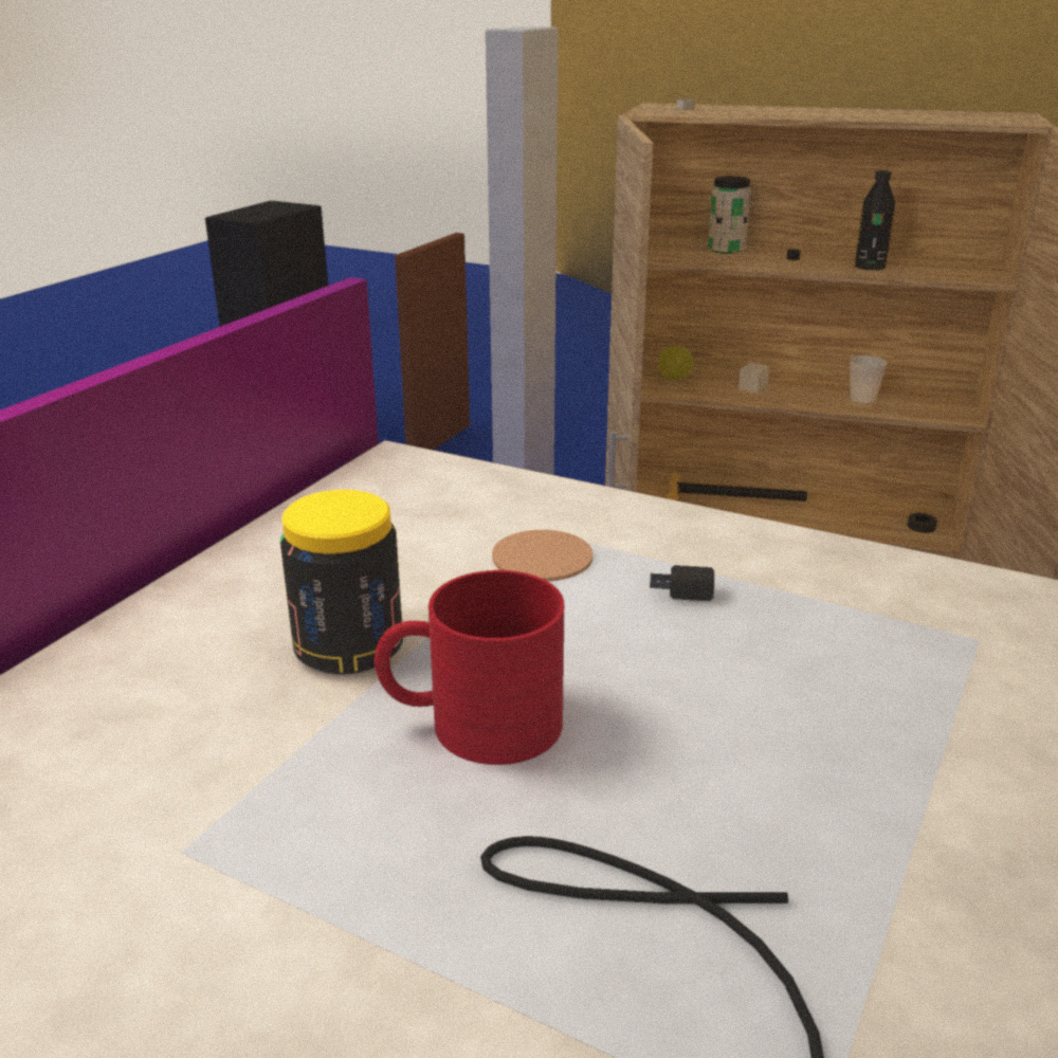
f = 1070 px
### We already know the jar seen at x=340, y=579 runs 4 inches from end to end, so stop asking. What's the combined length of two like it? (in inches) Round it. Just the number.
8

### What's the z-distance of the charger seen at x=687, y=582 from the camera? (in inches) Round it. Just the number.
26

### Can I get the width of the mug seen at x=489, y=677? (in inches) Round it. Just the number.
4

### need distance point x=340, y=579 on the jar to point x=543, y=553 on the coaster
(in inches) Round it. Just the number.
7

